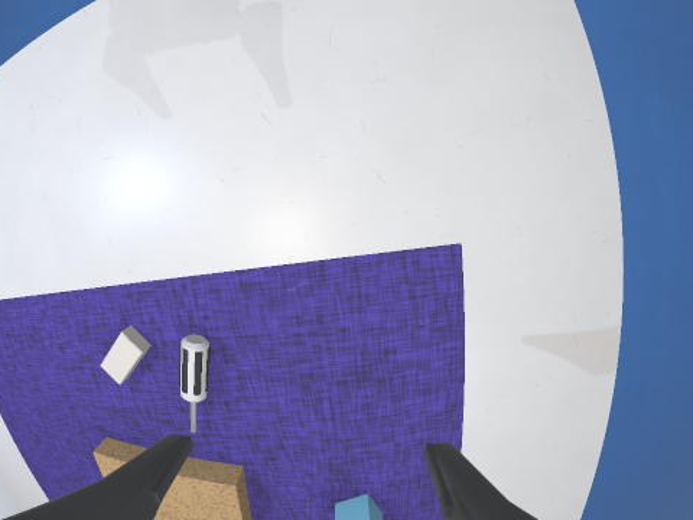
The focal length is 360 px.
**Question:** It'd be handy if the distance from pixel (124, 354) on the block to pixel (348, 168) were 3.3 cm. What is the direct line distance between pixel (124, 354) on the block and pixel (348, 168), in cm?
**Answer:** Approximately 23cm

